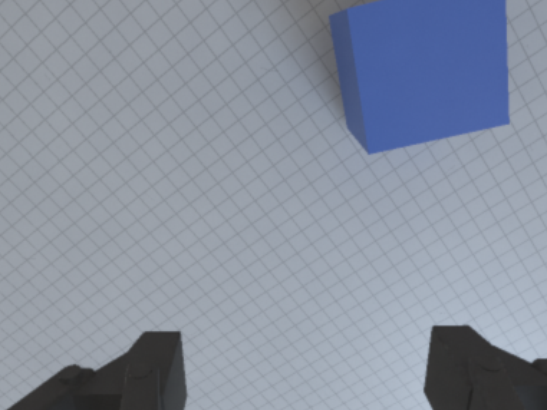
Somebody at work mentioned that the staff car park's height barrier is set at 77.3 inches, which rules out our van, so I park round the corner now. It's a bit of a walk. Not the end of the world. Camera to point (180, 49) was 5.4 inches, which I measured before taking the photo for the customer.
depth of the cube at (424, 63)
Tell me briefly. Depth: 4.1 inches.
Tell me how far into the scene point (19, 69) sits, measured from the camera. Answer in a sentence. That's 5.5 inches.
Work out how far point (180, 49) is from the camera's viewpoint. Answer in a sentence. It's 5.4 inches away.
